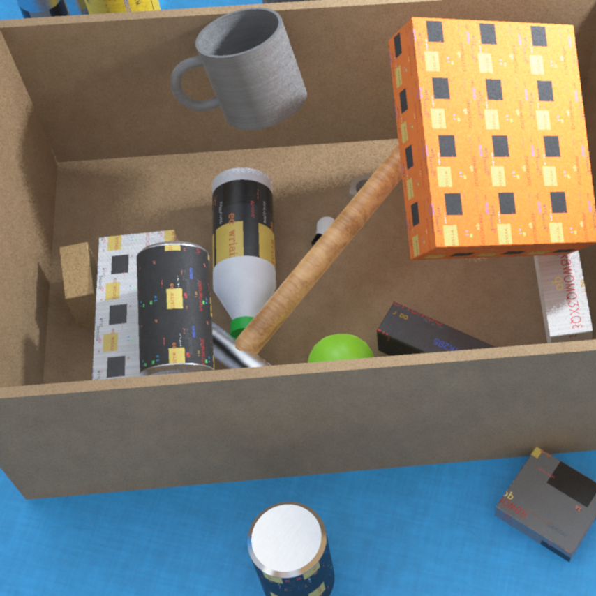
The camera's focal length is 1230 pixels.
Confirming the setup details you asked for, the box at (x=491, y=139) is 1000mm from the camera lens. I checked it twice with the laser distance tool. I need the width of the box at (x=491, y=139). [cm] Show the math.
Depth = 100.0 cm (as stated)
Opposite edges: (399, 145), (585, 126)
Apparent size = sqrt((585 - 399)**2 + (145 - 126)**2) = 187 px
Real size = depth * apparent size / focal length = 100.0 * 187 / 1230 = 15.2 cm
